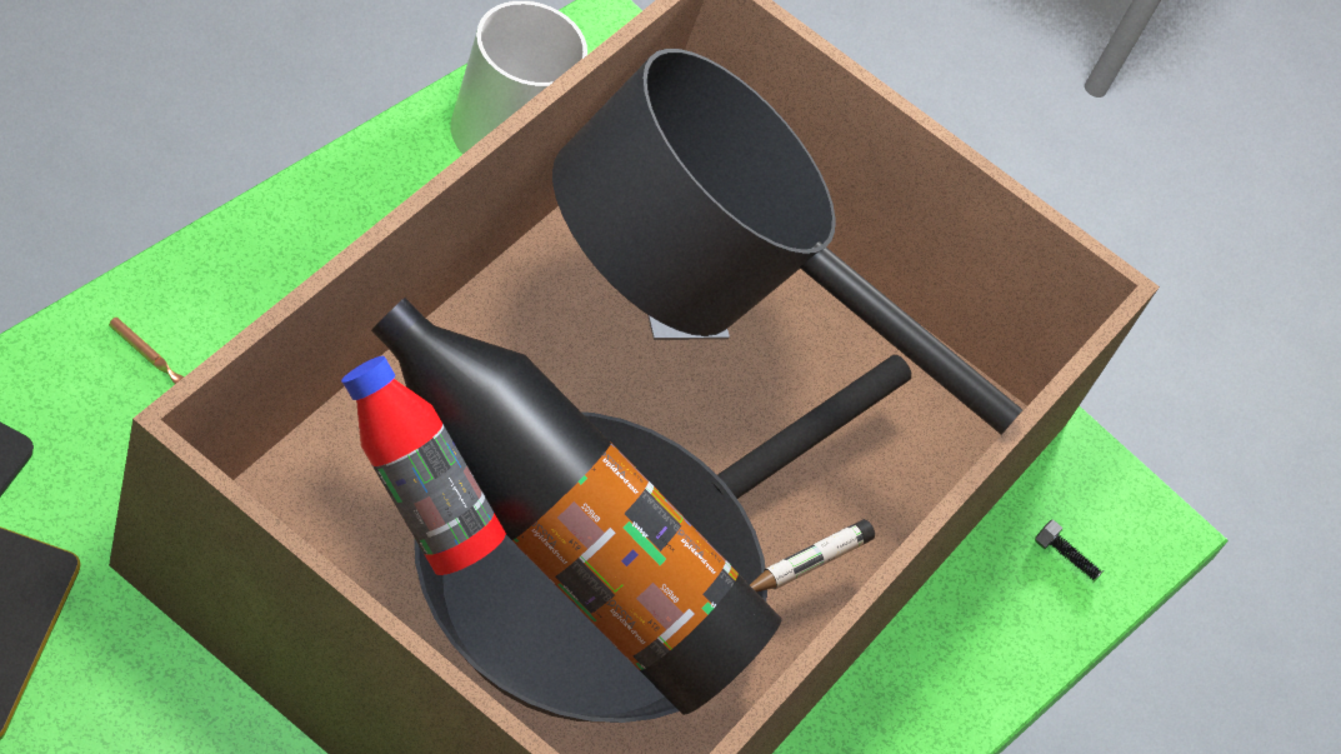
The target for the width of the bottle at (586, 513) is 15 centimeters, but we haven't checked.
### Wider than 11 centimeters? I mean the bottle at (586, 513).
nope

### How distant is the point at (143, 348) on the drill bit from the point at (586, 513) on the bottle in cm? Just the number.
37

